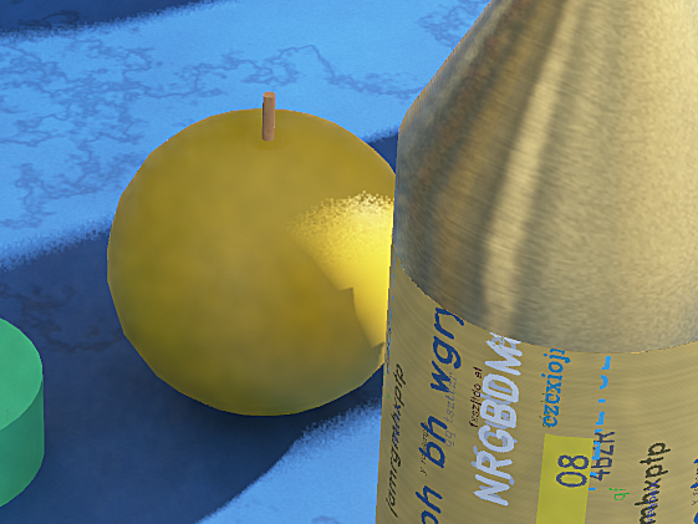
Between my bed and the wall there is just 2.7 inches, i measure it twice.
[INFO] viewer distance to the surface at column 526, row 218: 17 inches
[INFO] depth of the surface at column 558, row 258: 17 inches
